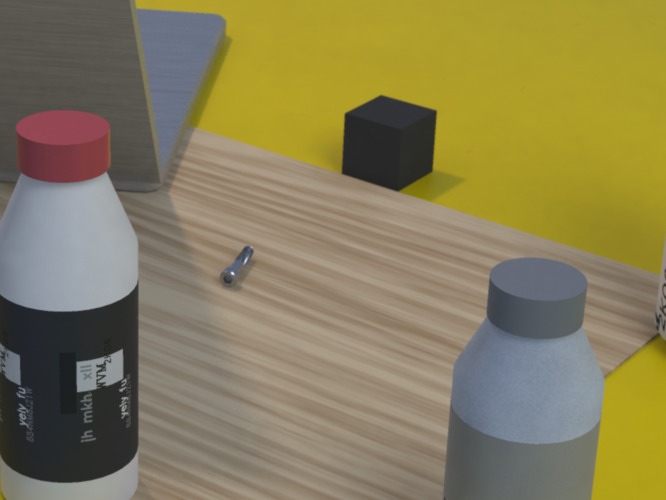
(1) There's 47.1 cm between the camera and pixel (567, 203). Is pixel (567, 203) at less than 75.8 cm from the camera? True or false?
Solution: True
